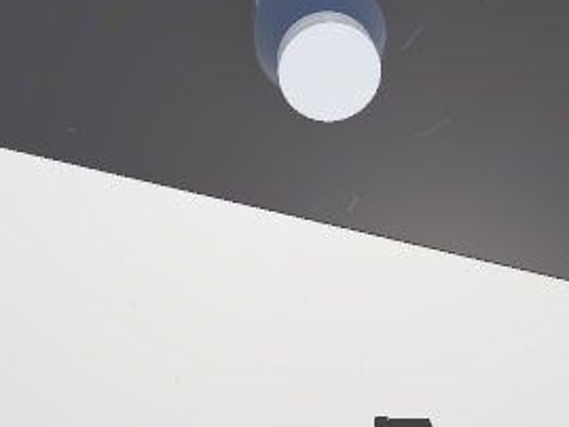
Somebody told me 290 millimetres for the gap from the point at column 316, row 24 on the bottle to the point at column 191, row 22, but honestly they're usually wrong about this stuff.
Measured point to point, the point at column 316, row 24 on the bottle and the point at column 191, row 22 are 138 millimetres apart.
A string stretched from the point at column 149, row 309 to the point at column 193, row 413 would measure 168 millimetres.
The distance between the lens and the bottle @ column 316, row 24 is 282 millimetres.
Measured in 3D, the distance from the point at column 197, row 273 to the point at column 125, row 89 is 826 millimetres.
